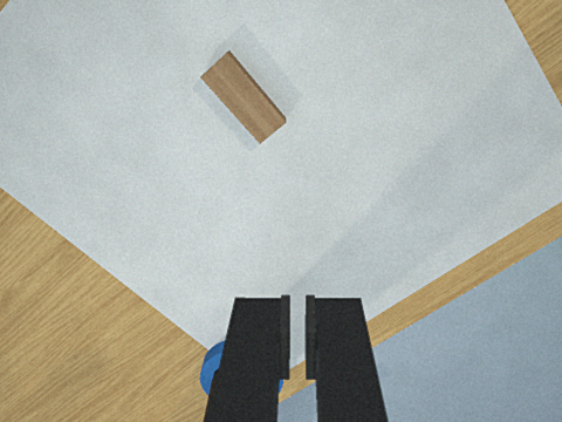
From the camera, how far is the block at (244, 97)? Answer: 323 millimetres.
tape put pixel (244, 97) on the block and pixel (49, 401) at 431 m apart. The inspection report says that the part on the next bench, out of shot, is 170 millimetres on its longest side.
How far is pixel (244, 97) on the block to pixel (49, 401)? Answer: That 431 m doesn't fit this picture. I'd estimate 431 millimetres.
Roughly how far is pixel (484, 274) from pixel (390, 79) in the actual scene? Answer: 219 millimetres.
